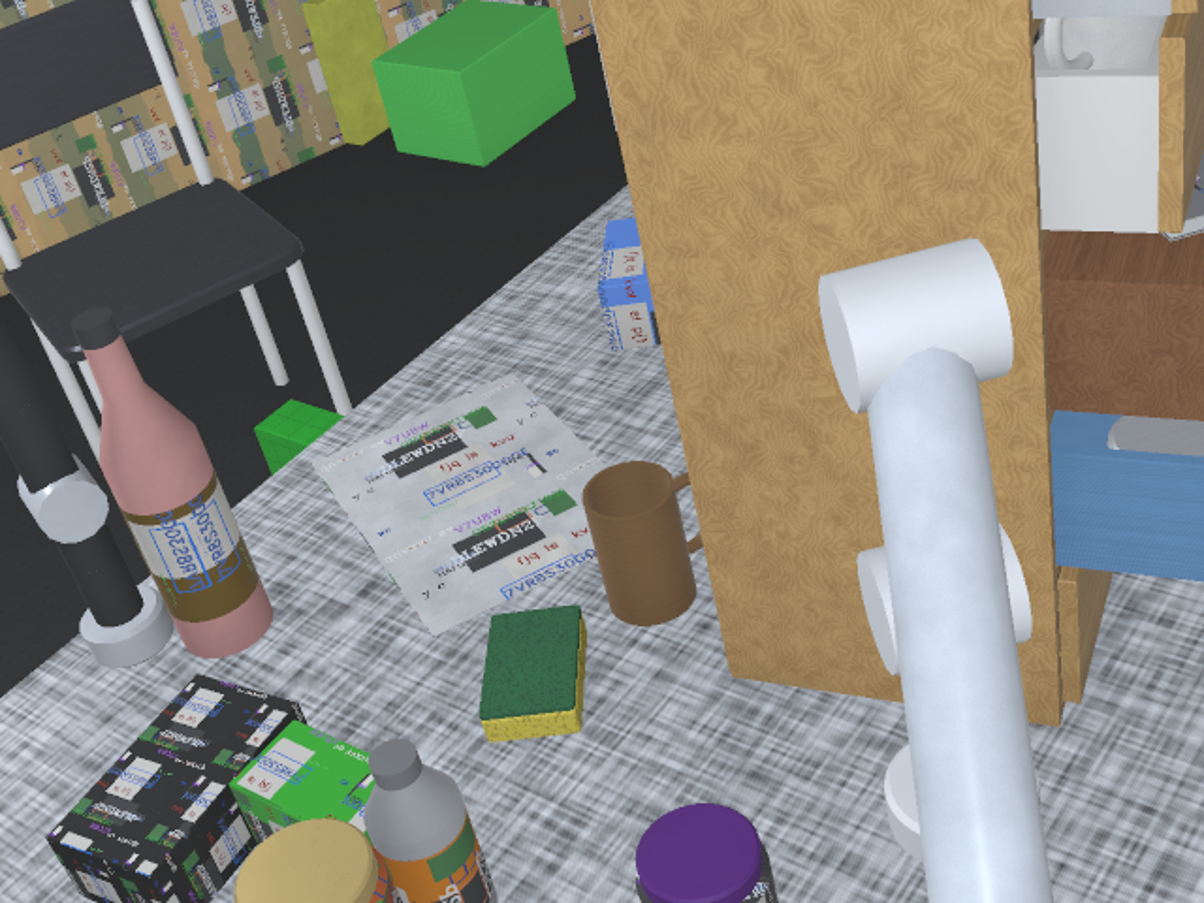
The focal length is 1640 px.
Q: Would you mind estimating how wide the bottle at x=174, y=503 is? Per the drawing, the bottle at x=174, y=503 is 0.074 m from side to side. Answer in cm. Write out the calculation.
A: True size = 7.4 cm, as given
No estimate is needed, so the answer is 7.4 cm.
